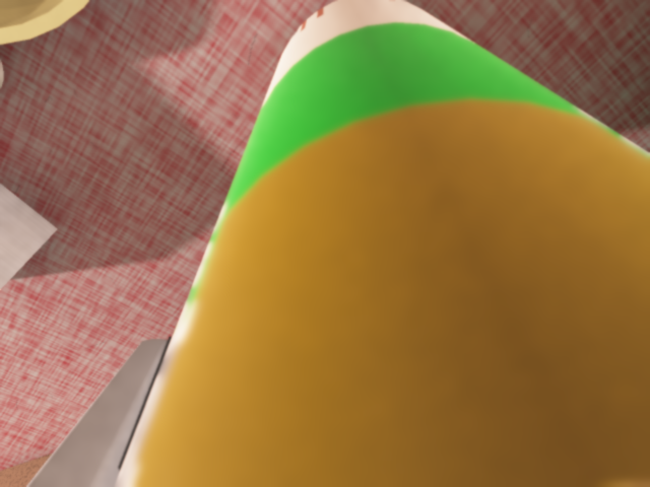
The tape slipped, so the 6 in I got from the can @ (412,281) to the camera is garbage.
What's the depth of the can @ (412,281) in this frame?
0.7 in

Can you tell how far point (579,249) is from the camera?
0.7 in

